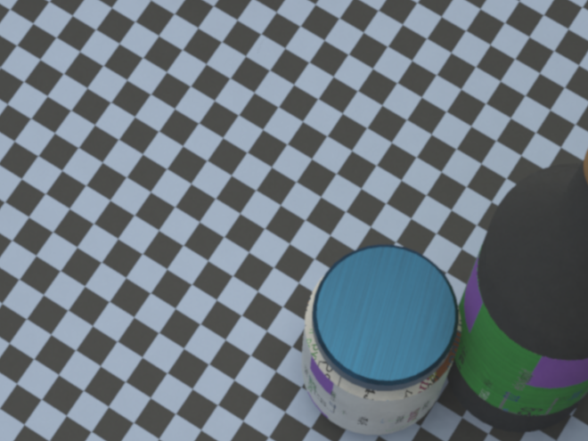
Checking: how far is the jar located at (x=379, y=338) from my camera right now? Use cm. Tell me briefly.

Approximately 81.8cm.

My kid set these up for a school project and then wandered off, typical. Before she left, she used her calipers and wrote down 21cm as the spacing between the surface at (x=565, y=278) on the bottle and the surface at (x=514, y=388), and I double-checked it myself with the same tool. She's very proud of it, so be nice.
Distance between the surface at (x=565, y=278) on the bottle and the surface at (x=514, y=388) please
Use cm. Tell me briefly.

No need to estimate: it's 21cm.

